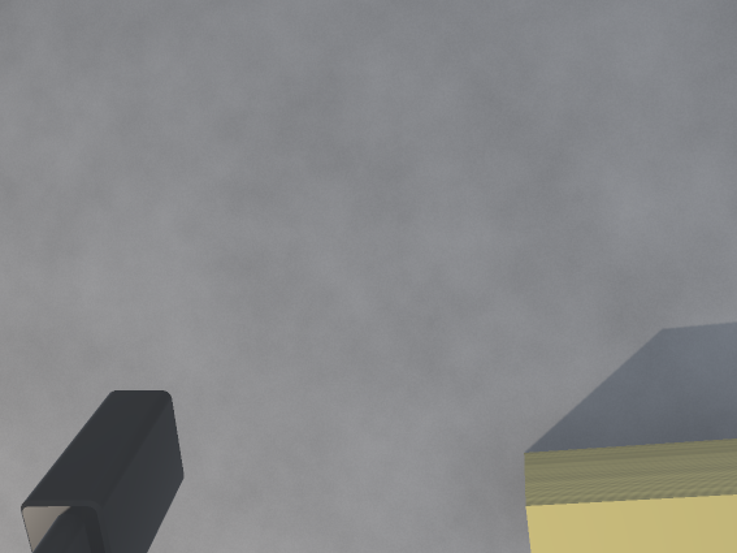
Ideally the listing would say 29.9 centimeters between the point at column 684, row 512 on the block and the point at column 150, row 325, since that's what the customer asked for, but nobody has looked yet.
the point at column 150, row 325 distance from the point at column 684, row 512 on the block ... 22.8 centimeters
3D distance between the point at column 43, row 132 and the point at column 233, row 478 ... 17.9 centimeters
